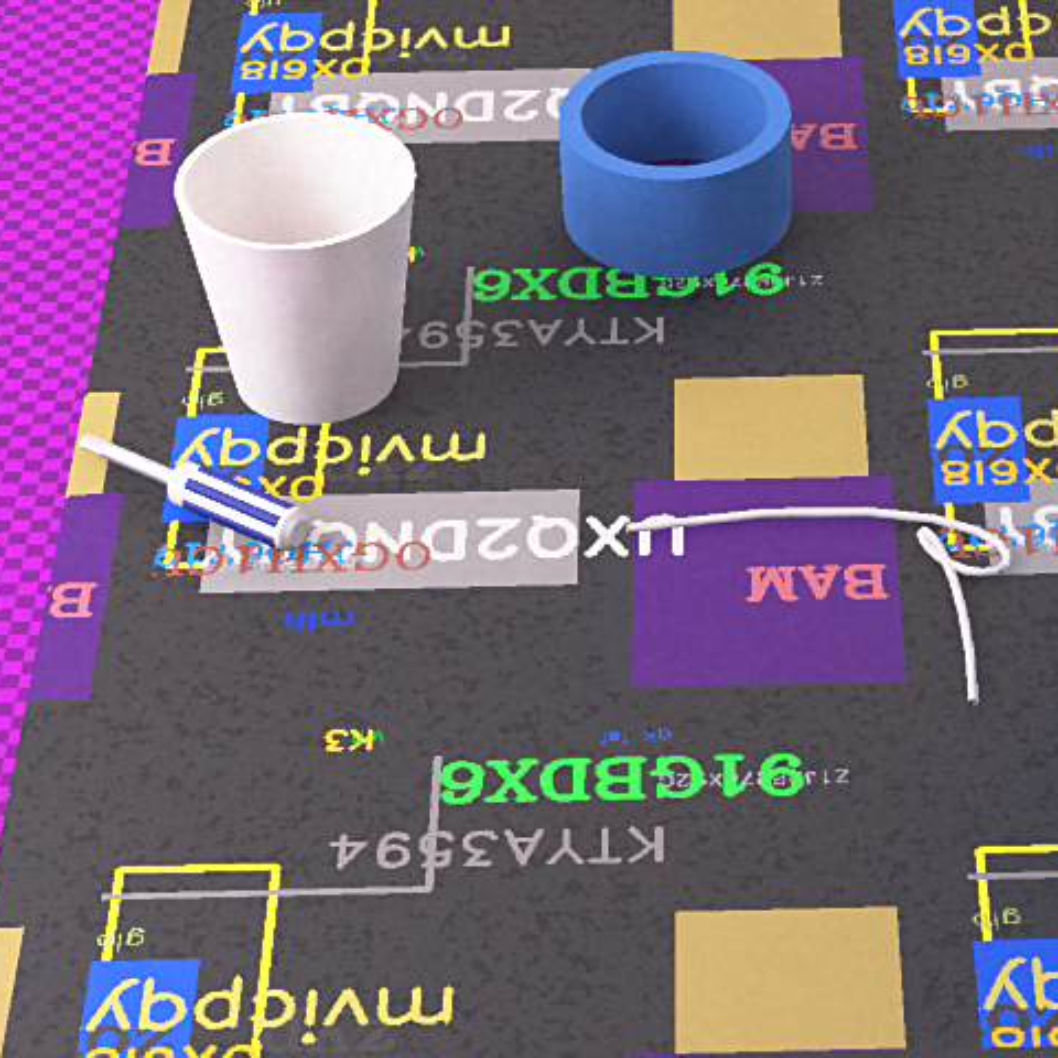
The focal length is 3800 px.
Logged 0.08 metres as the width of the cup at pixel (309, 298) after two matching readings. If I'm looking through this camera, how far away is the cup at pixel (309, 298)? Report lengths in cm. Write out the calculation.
Actual size ~ 8.0 cm (as stated)
Opposite edges: (210, 298), (408, 234)
Size in the image = sqrt((408 - 210)**2 + (298 - 234)**2) = 208 px
Depth = focal length * actual size / size in the image = 3800 * 8.0 / 208 = 146.2 cm
